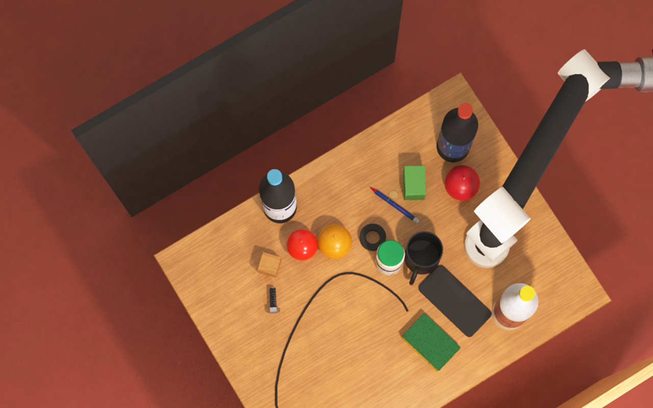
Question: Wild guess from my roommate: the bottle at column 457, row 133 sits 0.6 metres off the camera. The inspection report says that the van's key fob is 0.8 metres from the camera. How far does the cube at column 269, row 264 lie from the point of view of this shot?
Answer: 3.1 metres.

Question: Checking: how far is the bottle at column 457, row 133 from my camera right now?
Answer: I'd say 3 metres.

